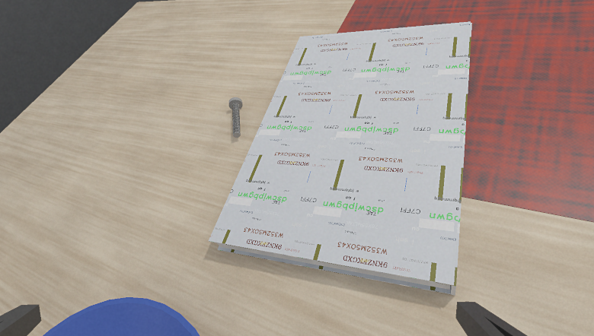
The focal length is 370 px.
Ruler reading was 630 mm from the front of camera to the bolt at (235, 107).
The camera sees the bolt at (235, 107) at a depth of 630 mm.
